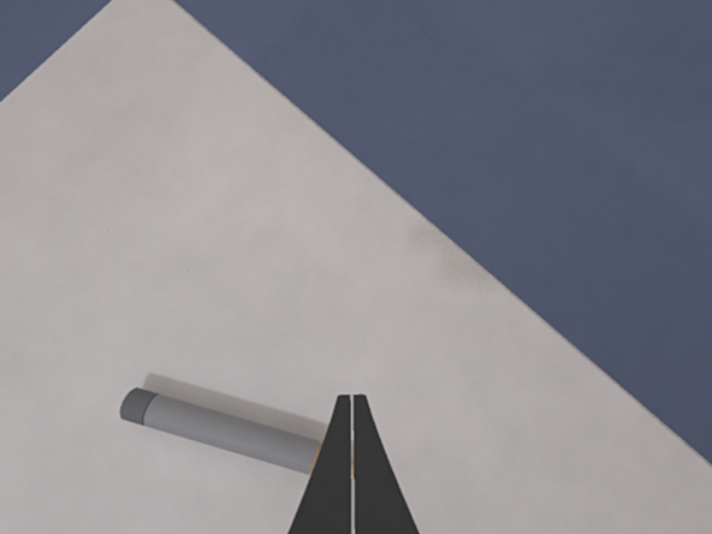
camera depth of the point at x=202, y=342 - 243 mm
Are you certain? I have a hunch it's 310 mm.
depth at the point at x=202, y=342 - 243 mm
